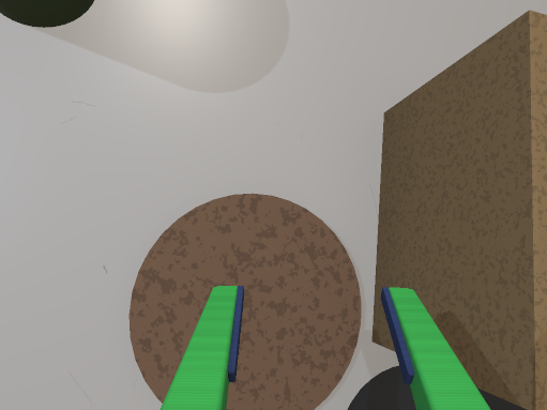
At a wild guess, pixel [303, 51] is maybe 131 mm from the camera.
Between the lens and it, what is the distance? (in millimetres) 202
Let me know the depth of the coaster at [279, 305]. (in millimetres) 178
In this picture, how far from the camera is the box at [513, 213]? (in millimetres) 117
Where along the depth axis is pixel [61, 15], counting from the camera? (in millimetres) 168
